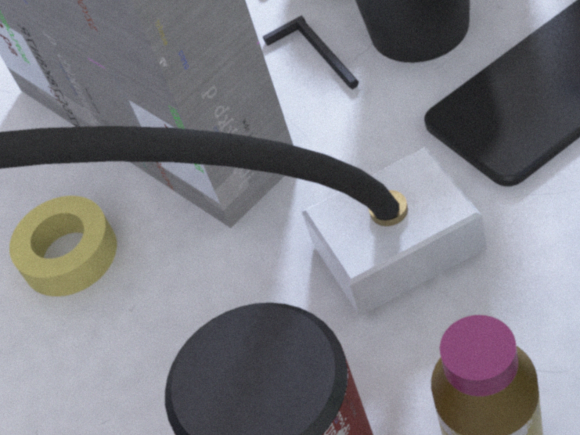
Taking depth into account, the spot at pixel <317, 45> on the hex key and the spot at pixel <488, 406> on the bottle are 315 millimetres apart.
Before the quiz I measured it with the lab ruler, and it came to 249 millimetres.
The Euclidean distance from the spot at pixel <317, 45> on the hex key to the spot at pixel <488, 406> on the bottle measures 249 millimetres.
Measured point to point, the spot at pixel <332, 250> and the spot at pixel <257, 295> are 45 millimetres apart.
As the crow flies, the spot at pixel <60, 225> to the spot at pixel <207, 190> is 77 millimetres.
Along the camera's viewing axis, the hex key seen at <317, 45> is 547 millimetres out.
